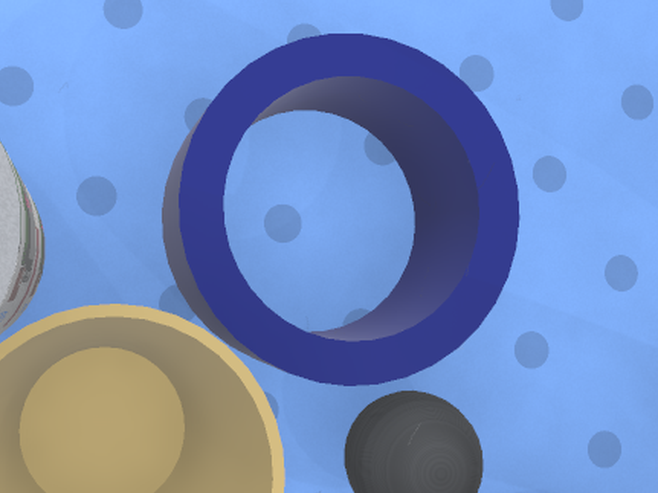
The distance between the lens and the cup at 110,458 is 10 inches.
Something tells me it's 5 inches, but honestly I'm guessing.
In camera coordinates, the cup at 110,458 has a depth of 10 inches.
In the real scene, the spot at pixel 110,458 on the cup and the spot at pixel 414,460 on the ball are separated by 4 inches, point to point.
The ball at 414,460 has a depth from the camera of 10 inches.
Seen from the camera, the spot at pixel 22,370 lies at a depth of 9 inches.
